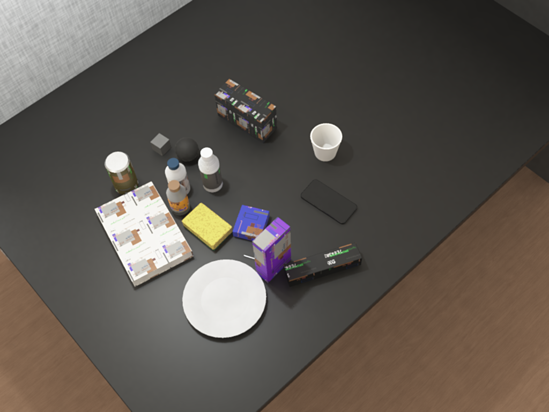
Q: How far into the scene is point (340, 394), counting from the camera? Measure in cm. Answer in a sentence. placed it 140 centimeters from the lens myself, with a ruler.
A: Relative to the camera, point (340, 394) sits at a depth of 140 centimeters.
